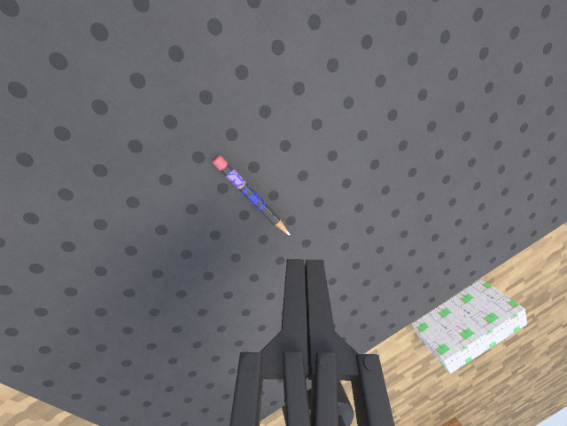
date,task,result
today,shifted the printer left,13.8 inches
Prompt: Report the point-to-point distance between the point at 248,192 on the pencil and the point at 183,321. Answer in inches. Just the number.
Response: 5.5

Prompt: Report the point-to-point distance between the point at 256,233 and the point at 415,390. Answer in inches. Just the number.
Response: 98.1

